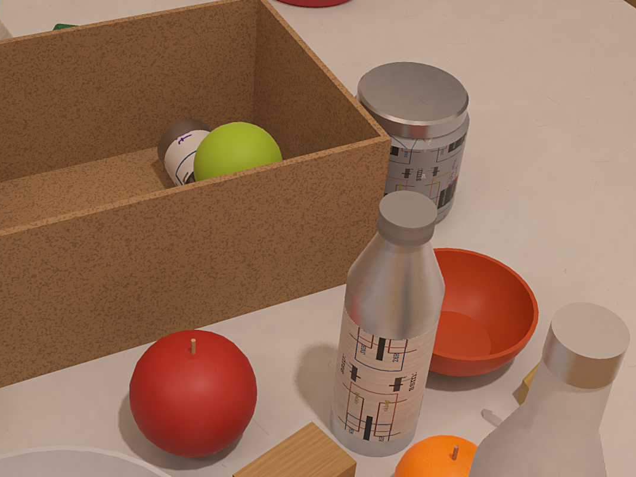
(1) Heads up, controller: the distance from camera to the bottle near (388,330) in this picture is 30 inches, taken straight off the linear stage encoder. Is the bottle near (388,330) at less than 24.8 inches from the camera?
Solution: no
